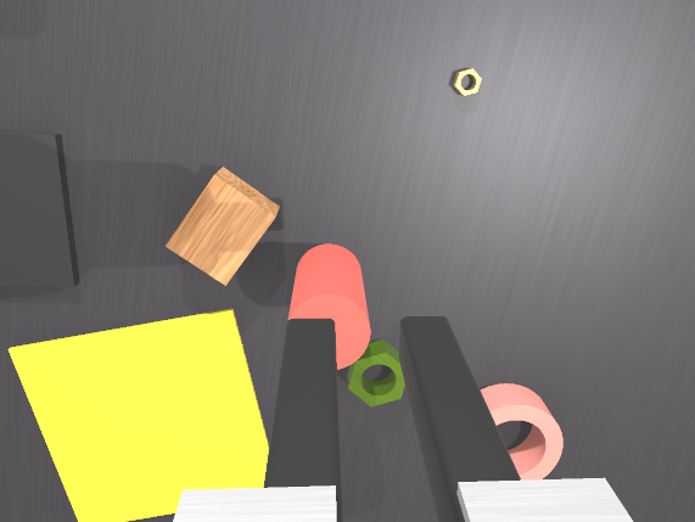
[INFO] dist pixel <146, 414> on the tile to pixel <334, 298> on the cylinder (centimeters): 13.8
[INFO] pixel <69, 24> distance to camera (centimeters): 22.4
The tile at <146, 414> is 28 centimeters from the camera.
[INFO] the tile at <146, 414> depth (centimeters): 28
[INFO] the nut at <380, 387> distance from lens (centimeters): 27.4
